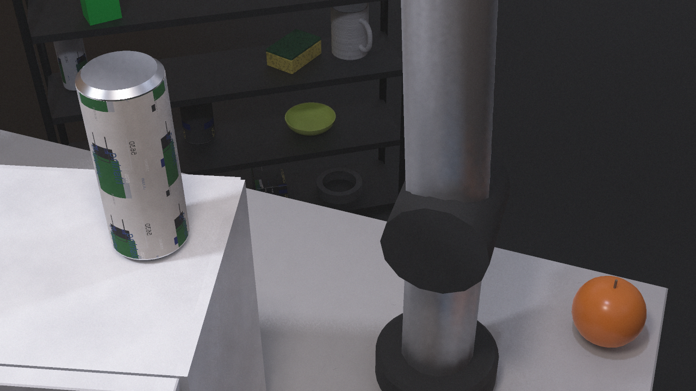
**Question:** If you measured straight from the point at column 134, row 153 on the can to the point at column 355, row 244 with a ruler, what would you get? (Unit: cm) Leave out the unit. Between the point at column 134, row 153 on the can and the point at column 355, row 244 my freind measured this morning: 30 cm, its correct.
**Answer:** 30

